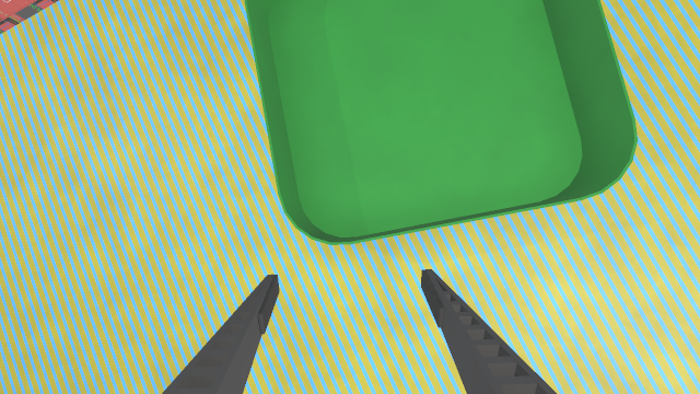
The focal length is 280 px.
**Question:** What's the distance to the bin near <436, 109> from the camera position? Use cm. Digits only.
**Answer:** 30

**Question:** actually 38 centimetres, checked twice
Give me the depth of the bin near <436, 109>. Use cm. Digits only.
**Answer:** 38

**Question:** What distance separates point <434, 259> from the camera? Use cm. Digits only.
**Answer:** 37.1

